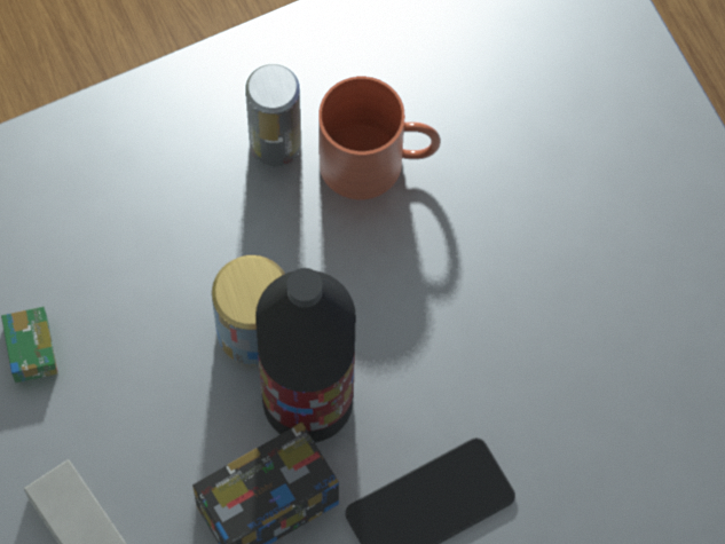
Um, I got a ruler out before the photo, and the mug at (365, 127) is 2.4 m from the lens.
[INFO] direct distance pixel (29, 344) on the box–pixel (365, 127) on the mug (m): 0.42
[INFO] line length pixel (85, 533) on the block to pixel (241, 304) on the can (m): 0.26
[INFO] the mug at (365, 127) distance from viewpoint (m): 2.4
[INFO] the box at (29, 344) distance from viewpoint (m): 2.28
